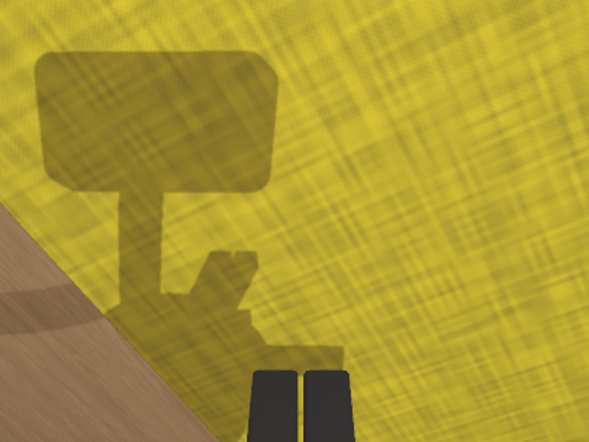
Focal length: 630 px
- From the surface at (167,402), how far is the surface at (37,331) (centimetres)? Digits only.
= 35.8
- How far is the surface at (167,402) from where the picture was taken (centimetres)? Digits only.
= 156.1
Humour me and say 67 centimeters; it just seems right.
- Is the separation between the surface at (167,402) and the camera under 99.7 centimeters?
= no
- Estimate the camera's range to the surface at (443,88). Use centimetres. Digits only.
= 21.3
